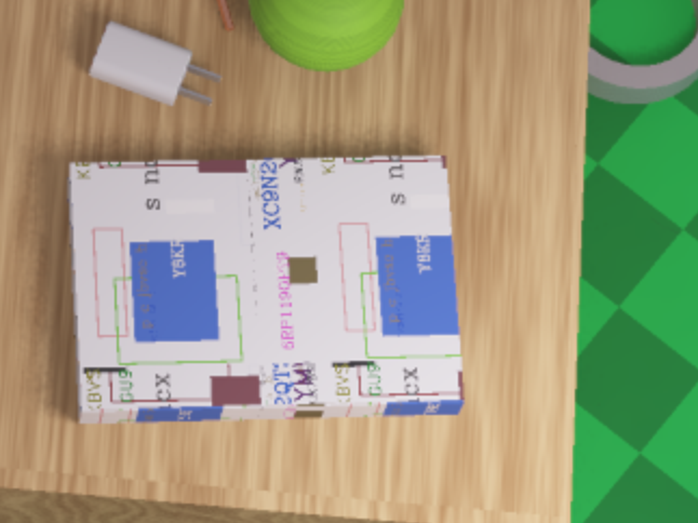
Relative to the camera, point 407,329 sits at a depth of 2.21 m.
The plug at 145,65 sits 2.25 m from the camera.
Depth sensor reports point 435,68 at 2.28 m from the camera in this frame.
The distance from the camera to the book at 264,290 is 2.21 m.
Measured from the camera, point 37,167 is 2.24 m away.
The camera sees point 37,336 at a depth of 2.21 m.
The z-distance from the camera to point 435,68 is 2.28 m.
